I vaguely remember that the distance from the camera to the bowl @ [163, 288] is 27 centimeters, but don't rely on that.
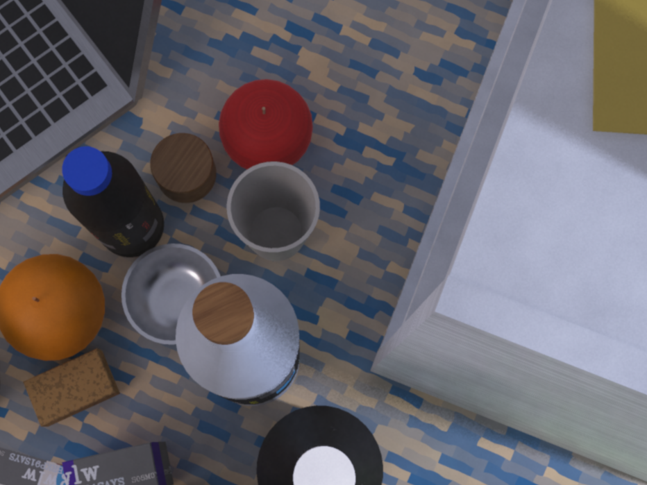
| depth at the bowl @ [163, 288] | 78 centimeters |
